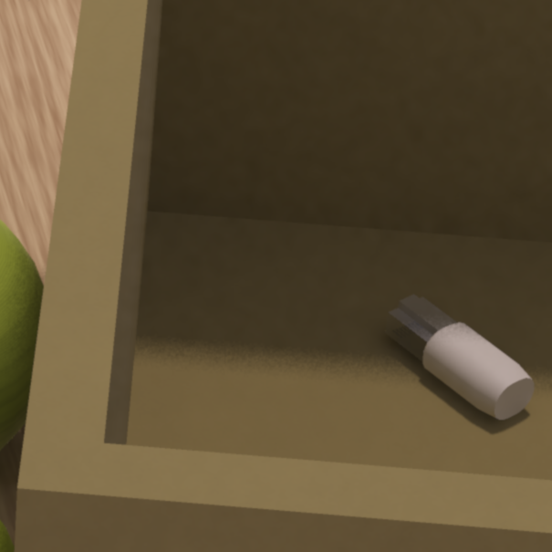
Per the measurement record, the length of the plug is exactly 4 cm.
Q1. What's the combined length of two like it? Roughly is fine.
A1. 8 cm

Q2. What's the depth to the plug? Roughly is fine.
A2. 73 cm

